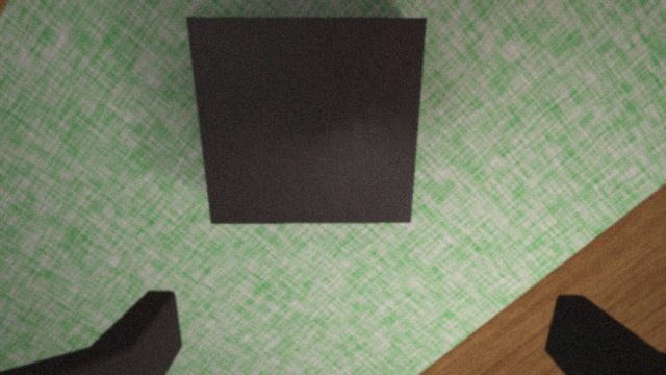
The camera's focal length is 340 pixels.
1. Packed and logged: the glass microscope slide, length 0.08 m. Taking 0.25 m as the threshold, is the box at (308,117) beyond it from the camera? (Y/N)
Y
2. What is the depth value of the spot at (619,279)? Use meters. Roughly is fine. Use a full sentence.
The z-distance from the camera to the spot at (619,279) is 1.47 m.
